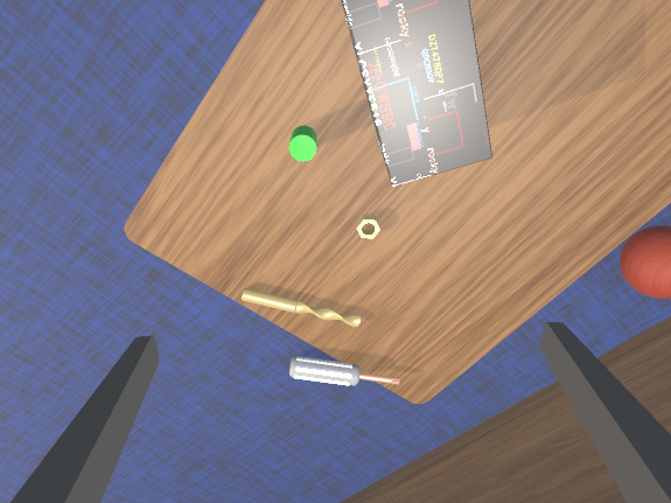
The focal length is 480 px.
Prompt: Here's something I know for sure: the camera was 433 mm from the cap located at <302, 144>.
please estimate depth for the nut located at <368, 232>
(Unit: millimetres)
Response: That's 509 mm.

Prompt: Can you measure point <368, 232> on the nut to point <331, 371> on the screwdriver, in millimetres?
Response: It comes to 188 mm.

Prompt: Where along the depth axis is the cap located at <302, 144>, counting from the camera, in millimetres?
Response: It's 433 mm.

